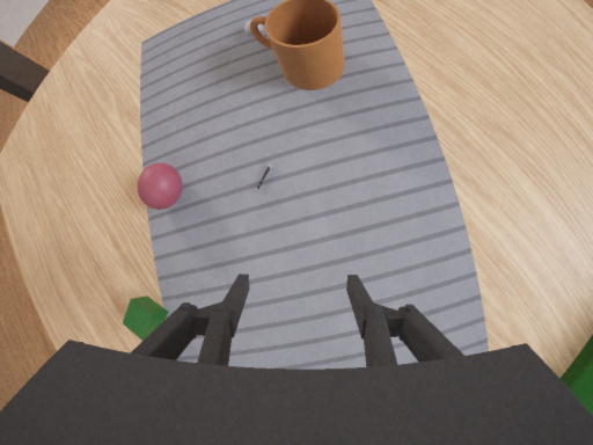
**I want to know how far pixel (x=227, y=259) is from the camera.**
0.341 m.

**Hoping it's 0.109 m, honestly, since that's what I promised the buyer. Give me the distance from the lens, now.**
It's about 0.341 m away.

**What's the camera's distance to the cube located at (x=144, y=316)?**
I'd say 0.313 m.

